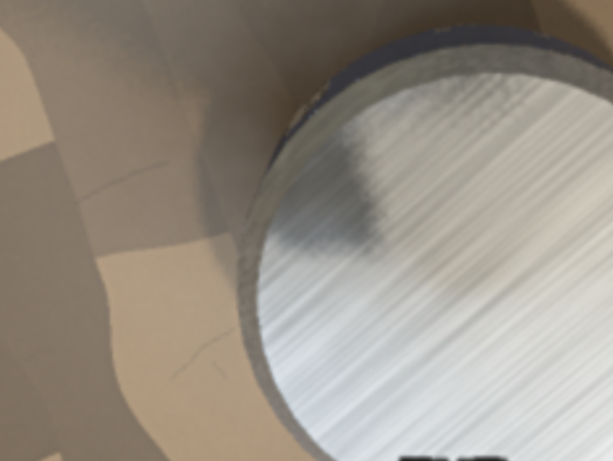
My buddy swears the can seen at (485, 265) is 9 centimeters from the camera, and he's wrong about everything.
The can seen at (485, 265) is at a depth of 19.1 centimeters.
